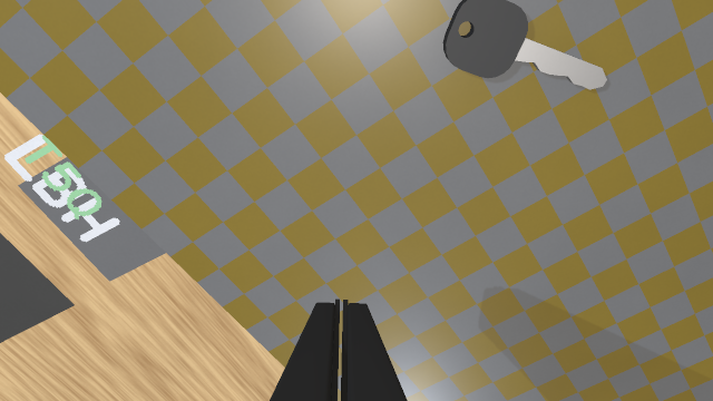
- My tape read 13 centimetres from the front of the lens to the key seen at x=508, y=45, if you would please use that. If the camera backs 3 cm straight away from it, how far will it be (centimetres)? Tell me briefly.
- It works out to 16 cm.
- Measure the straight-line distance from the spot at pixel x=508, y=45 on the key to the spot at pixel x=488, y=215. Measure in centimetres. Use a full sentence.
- Going straight from the spot at pixel x=508, y=45 on the key to the spot at pixel x=488, y=215 covers 5.5 cm.
